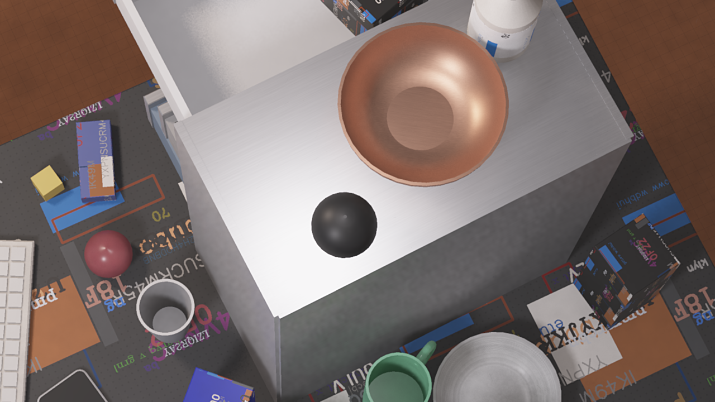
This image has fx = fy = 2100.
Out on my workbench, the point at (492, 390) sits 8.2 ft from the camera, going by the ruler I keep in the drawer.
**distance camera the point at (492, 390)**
8.2 ft

